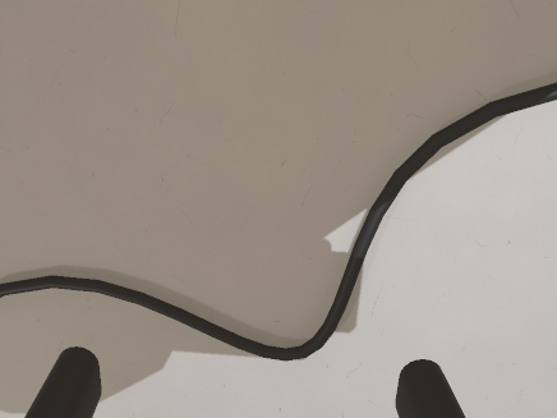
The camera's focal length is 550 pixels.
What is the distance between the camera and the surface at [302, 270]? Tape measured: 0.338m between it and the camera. 0.338m
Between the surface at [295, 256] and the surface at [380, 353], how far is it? 0.087m
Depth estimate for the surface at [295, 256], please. 0.335m
